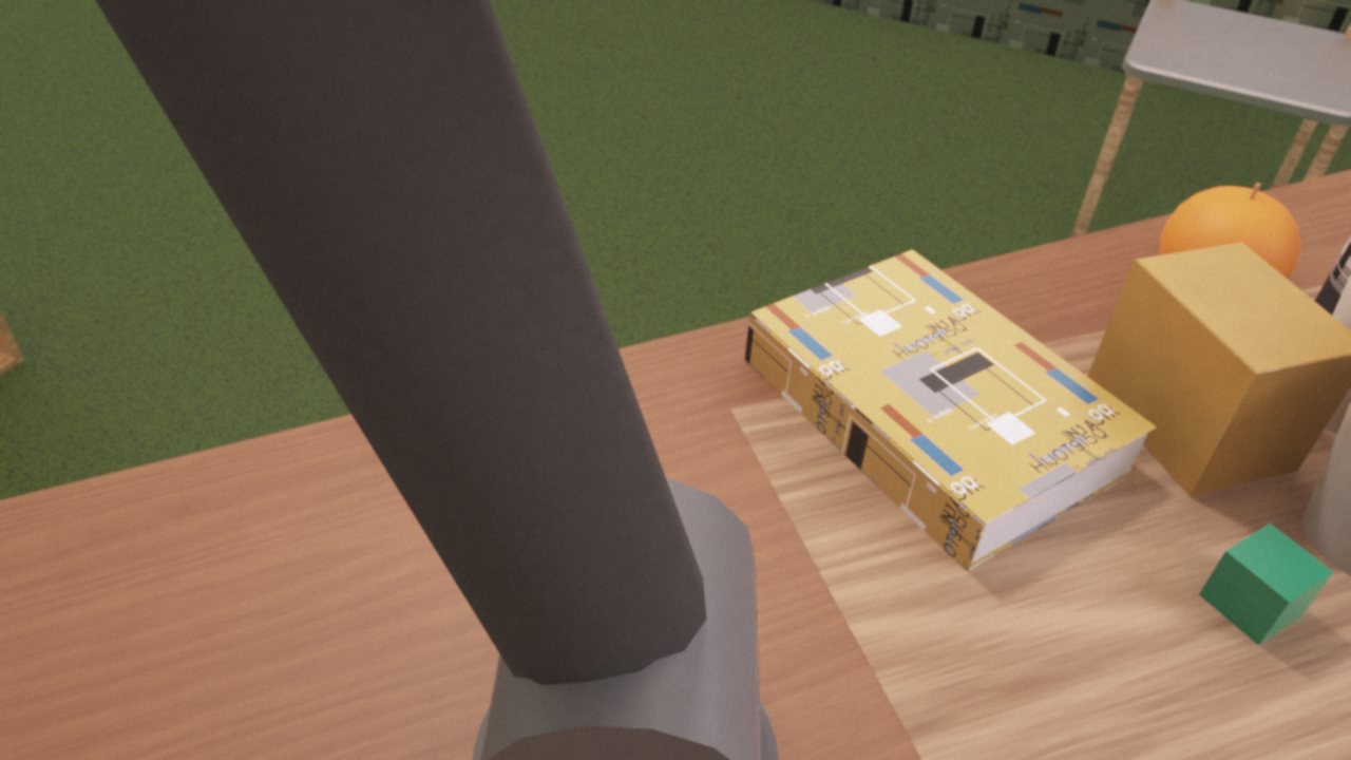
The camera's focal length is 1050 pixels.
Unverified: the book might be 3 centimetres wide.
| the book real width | 18 centimetres |
